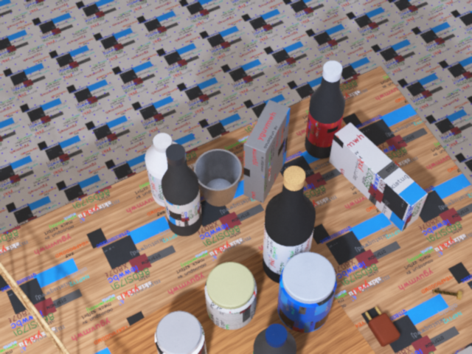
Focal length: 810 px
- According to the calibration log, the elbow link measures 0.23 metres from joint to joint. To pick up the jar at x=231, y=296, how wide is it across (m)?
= 0.08
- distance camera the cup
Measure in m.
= 1.45
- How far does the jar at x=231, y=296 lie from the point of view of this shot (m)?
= 1.24
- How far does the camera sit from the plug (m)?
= 1.3
